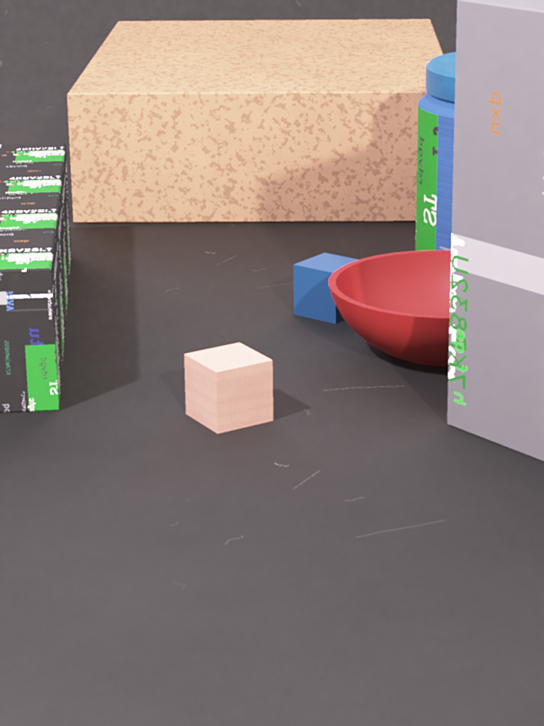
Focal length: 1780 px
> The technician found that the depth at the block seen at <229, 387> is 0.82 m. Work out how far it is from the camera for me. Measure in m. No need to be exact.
The depth is 0.82 m.
